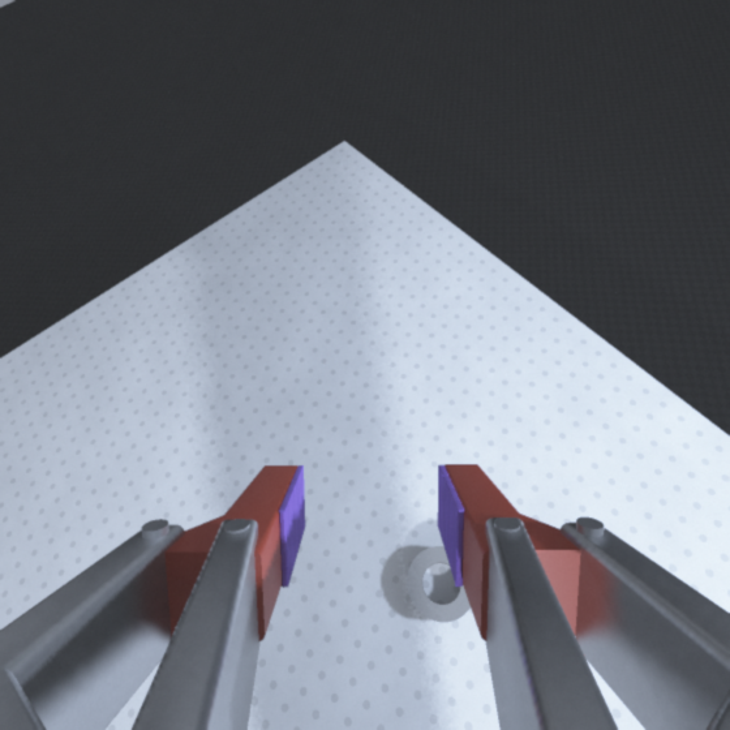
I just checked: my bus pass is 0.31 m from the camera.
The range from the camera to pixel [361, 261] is 0.562 m.
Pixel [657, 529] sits 0.376 m from the camera.
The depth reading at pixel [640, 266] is 1.329 m.
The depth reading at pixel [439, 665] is 0.356 m.
